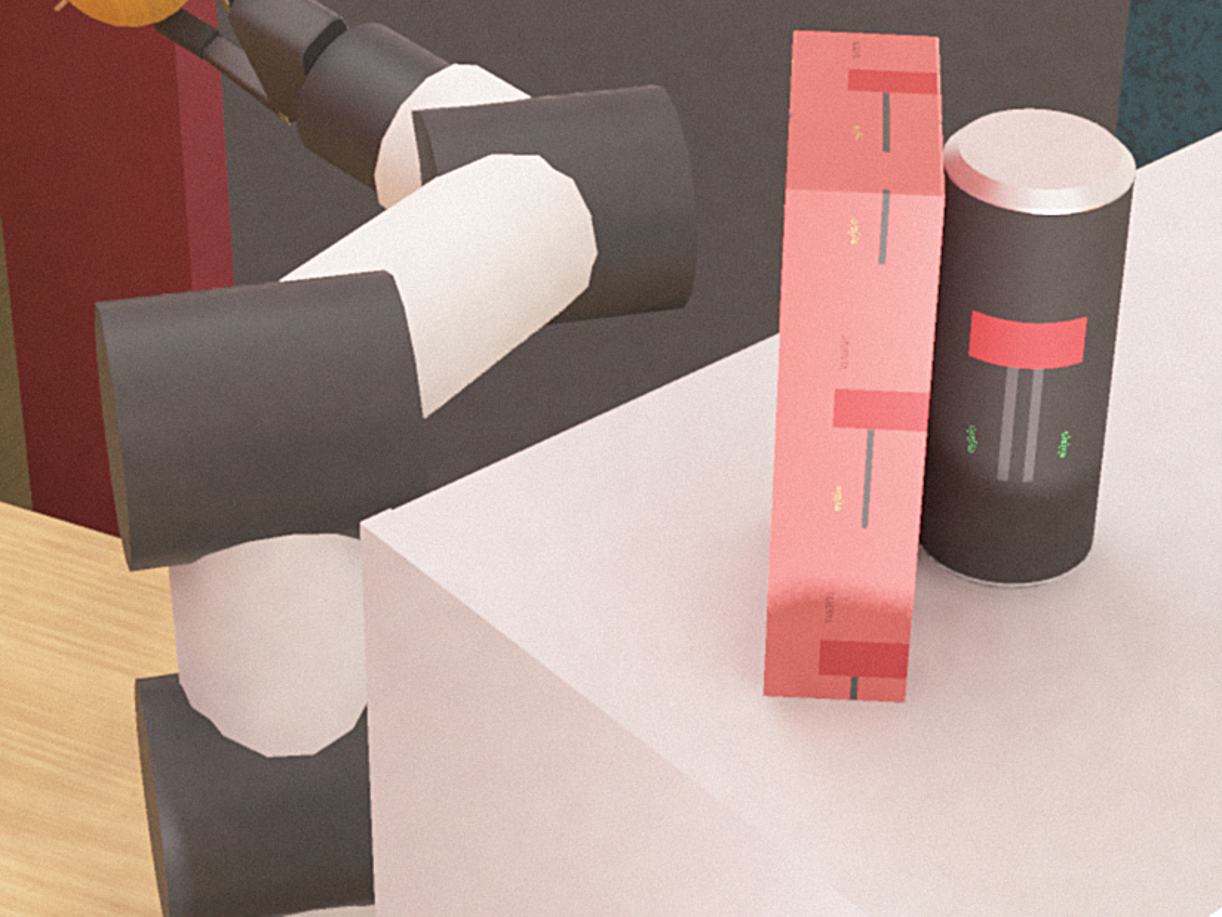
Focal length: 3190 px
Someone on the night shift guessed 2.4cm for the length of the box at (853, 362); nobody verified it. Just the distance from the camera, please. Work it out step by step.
True size ≈ 18.3 cm
Endpoints: (841, 699), (872, 34)
Size in pixels = sqrt((872 - 841)^2 + (699 - 34)^2) = 666 px
Distance = focal length * true size / size in pixels = 3190 * 18.3 / 666 = 87.7 cm
